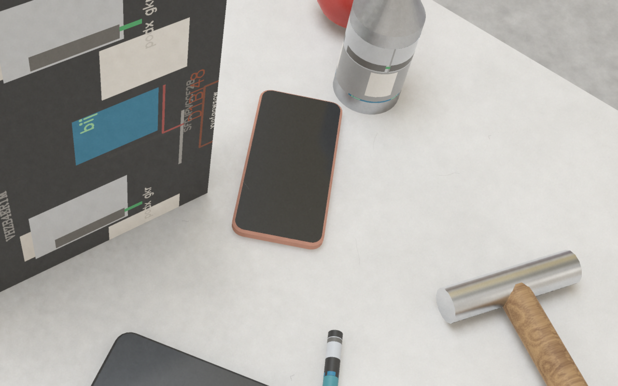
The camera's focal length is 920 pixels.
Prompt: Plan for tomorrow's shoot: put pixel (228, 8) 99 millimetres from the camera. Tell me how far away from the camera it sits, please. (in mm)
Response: 822 millimetres

